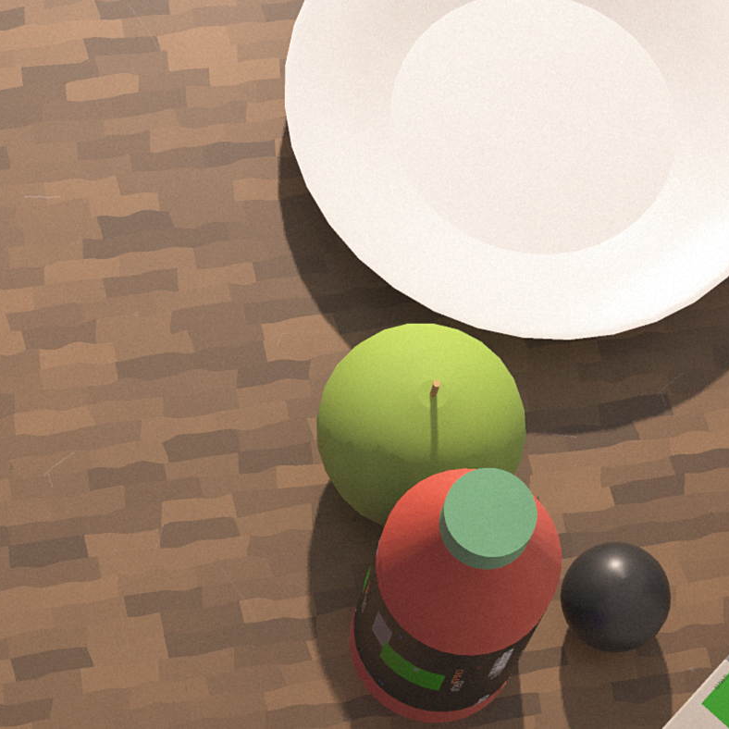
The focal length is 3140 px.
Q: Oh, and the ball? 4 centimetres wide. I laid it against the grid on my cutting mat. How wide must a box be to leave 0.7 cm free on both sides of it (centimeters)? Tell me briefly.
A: It works out to 5.4 cm.
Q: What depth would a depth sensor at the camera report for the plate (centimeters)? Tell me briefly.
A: 123.4 cm from the camera.
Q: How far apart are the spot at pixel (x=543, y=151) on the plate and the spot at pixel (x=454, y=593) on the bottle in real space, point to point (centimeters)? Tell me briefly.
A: 25.4 cm
